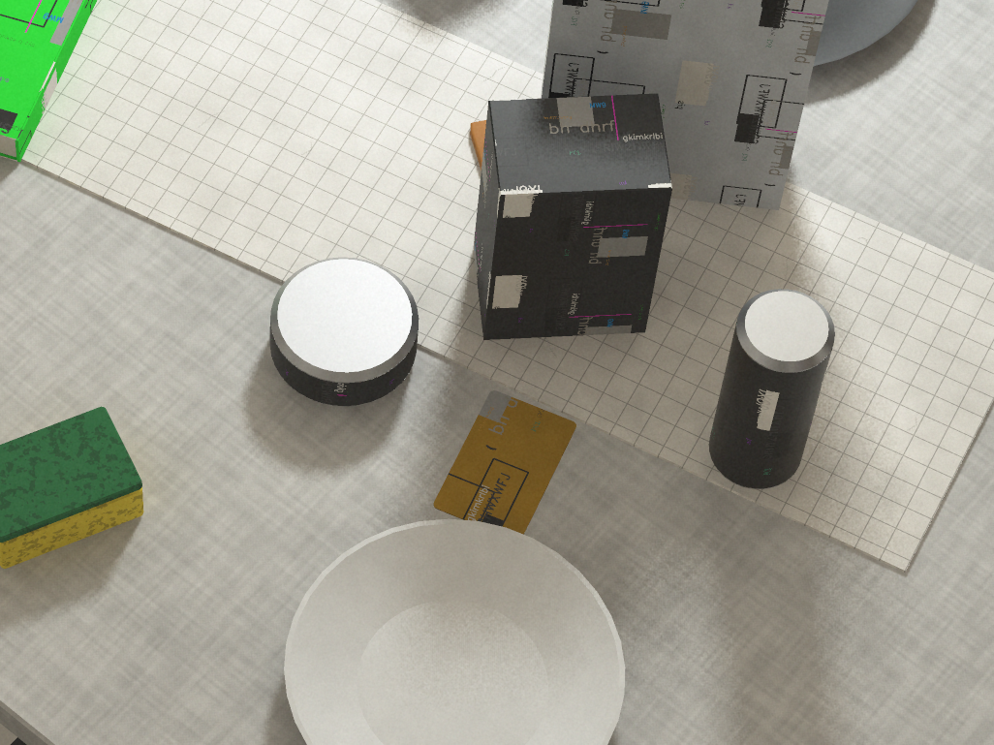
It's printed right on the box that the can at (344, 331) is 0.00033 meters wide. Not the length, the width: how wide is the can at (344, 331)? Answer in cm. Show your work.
0.00033 meters can't be right, so I'll go by the picture.
Depth ≈ 190.5 cm
Edge pixels: (270, 331), (418, 331)
Span in pixels = 418 − 270 = 148 px
Focal length ≈ 3350 px
Actual span = depth × span in pixels ÷ focal length = 190.5 × 148 ÷ 3350 = 8.4 cm
